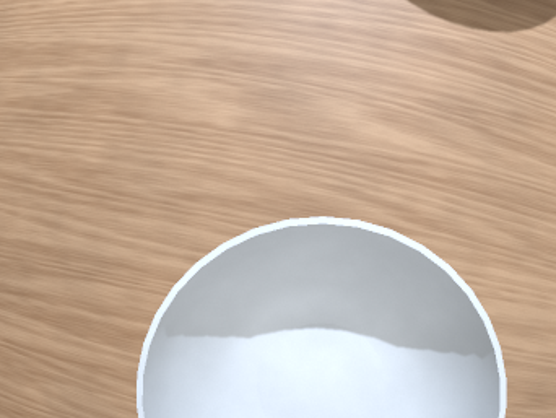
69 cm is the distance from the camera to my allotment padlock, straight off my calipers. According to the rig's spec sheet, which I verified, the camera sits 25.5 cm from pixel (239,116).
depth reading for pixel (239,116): 25.5 cm
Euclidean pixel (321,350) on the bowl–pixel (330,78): 14.6 cm
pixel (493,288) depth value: 23 cm
